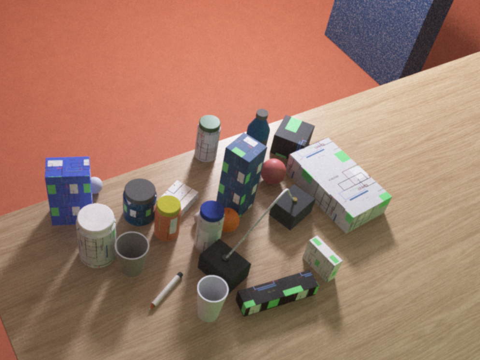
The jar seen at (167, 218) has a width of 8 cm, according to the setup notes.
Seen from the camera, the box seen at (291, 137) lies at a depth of 219 cm.
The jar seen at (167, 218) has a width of 8 cm.
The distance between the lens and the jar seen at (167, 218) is 187 cm.
